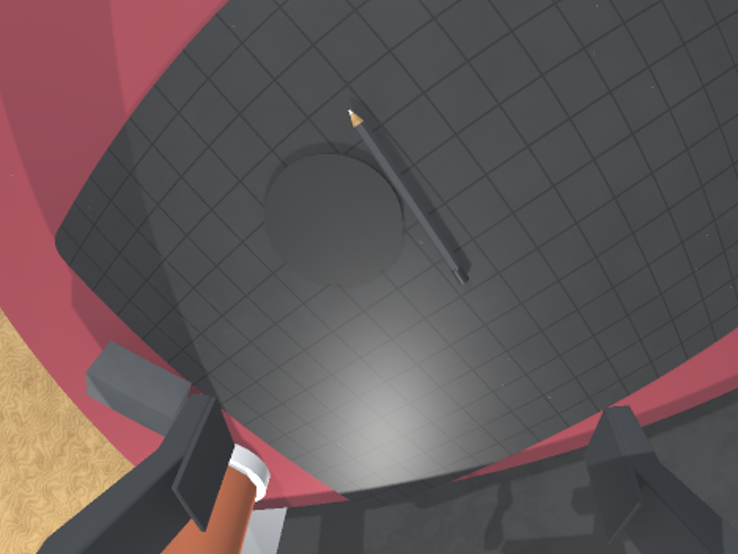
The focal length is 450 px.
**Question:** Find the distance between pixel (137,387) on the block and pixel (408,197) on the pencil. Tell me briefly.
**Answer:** roughly 276 mm

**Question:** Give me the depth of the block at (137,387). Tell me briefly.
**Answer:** Somewhere near 341 mm.

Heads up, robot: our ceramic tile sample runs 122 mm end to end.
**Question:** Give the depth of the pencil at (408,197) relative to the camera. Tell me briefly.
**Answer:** Maybe 260 mm.

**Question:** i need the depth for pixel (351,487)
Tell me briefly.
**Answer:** Depth: 429 mm.

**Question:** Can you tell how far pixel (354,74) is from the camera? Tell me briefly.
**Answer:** Somewhere near 234 mm.

